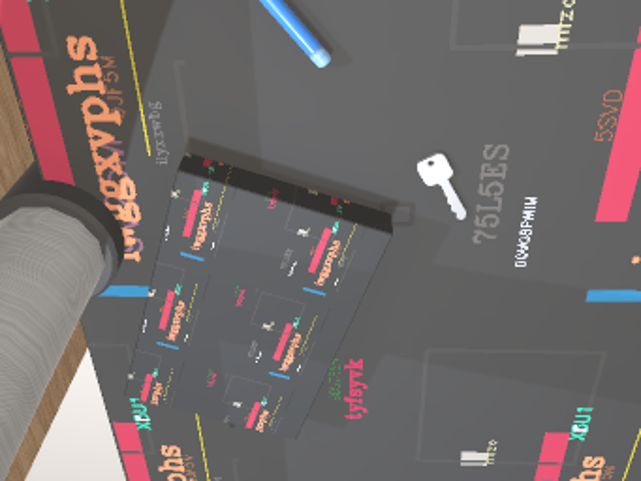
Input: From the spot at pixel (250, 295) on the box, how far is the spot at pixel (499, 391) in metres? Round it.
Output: ~0.21 m
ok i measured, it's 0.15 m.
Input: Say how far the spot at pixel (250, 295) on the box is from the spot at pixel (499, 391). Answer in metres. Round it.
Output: 0.15 m
